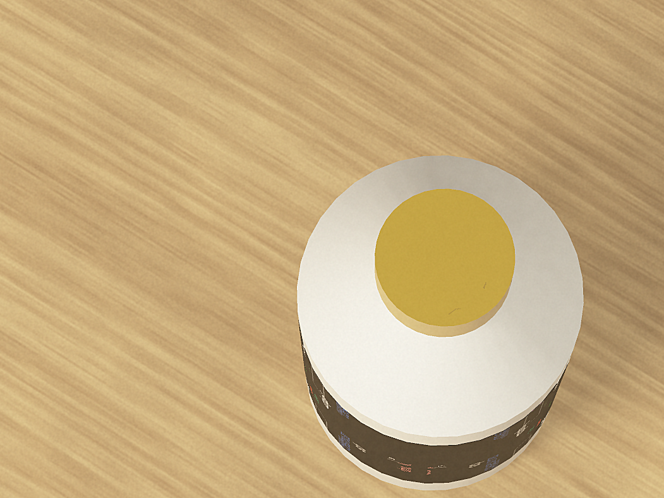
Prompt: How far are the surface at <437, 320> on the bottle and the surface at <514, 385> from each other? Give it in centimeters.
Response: 4 centimeters

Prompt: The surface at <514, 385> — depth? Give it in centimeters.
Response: 66.4 centimeters

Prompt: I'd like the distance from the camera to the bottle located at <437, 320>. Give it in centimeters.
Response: 63.2 centimeters

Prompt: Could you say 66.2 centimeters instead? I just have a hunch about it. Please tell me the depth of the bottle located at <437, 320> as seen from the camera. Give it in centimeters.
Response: 63.2 centimeters

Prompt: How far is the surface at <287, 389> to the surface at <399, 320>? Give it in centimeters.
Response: 13 centimeters

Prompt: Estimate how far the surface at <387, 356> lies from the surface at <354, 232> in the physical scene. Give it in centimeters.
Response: 2.9 centimeters

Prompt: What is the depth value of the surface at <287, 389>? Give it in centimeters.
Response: 77 centimeters

